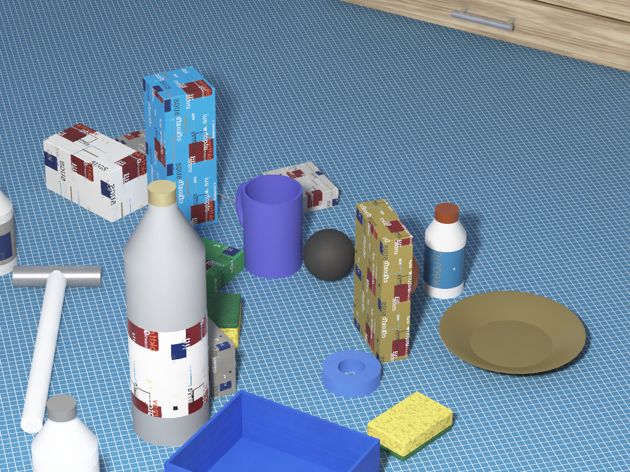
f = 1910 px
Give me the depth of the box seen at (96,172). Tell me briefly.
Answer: About 253 centimeters from the camera.
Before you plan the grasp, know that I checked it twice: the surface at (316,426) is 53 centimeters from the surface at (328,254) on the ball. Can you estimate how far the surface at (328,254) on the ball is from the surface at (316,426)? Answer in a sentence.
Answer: I get 53 centimeters.
